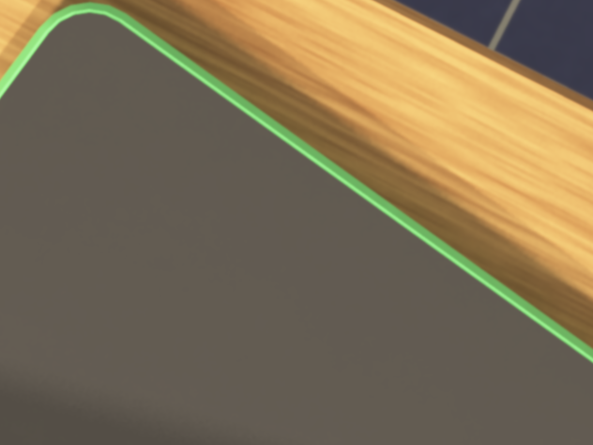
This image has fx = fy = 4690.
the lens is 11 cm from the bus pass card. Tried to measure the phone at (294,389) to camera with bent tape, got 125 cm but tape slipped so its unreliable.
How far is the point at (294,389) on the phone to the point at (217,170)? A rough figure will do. Approx. 4 cm.
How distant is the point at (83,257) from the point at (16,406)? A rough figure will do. Approx. 3 cm.
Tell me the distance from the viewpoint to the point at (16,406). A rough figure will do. Approx. 79 cm.
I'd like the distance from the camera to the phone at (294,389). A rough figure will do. Approx. 79 cm.
